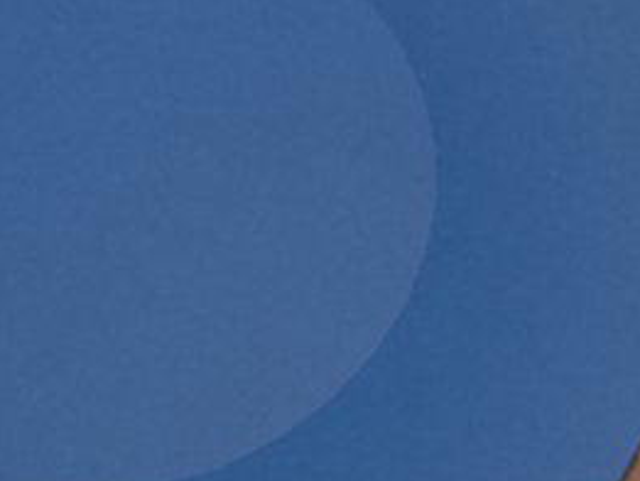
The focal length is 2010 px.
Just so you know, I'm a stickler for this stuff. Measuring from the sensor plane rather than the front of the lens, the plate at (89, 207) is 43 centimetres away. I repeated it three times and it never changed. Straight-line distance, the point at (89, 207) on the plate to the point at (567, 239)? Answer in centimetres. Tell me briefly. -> Straight line: 10.2 cm.
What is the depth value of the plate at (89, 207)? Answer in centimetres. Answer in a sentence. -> That's given as 43 cm.
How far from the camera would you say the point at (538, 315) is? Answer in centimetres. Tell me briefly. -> 40.8 cm.
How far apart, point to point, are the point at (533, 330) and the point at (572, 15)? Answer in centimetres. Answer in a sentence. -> I get 7.7 cm.
